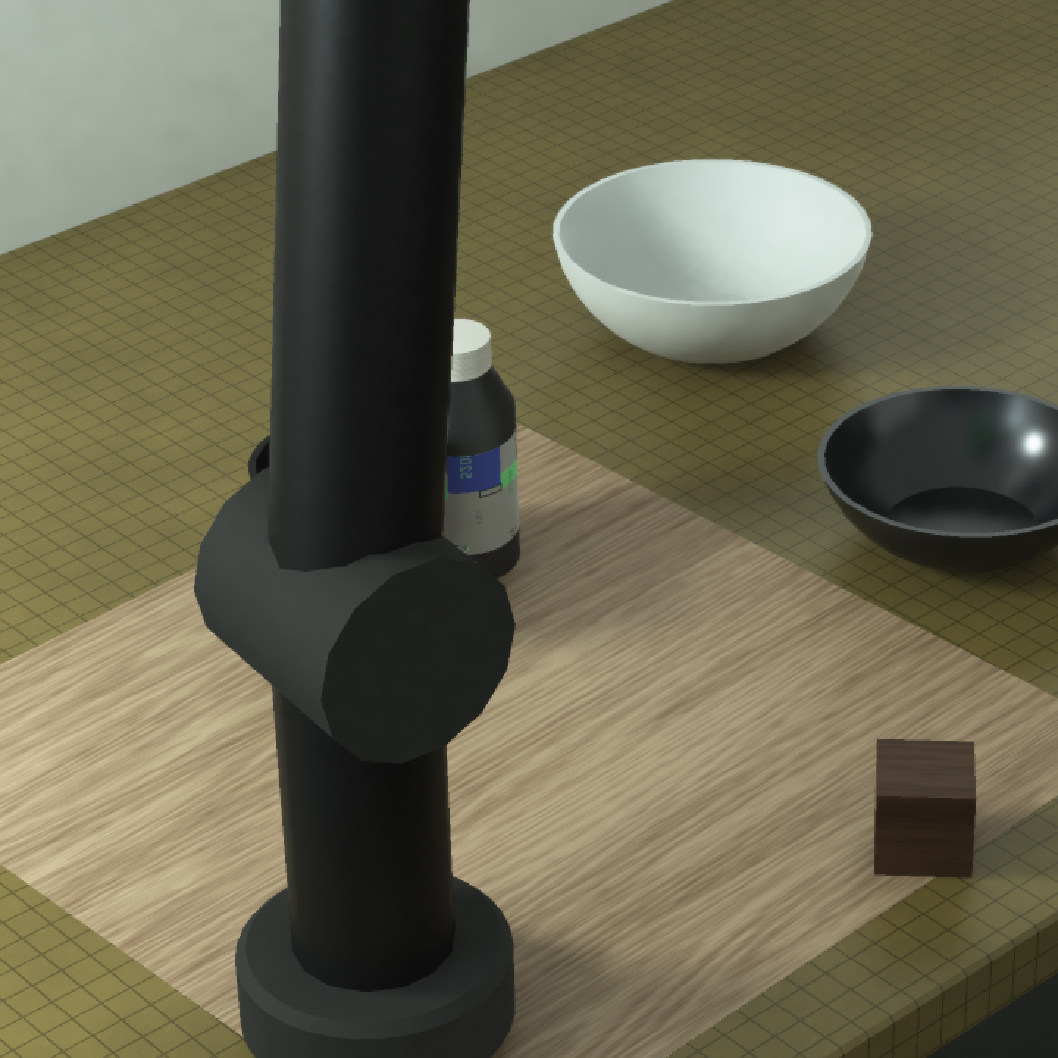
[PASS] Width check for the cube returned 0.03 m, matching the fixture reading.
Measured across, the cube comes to 0.03 m.
